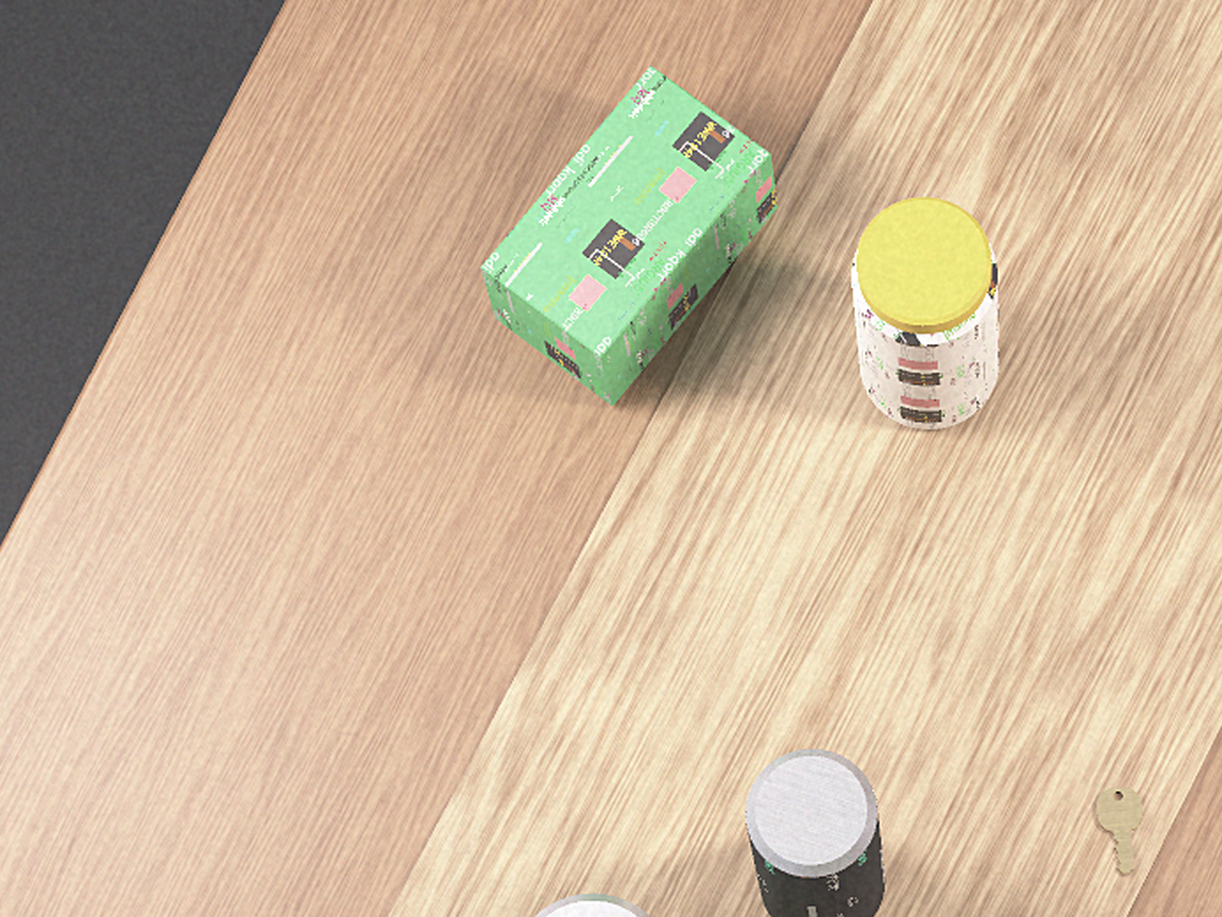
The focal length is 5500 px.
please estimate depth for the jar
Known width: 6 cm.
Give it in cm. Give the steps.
Real span = 6.0 cm (as stated)
Edges: (854, 314), (995, 310)
Span in the image = sqrt((995 - 854)**2 + (314 - 310)**2) = 141 px
Distance from the camera = focal length * real span / span in the image = 5500 * 6.0 / 141 = 234.0 cm
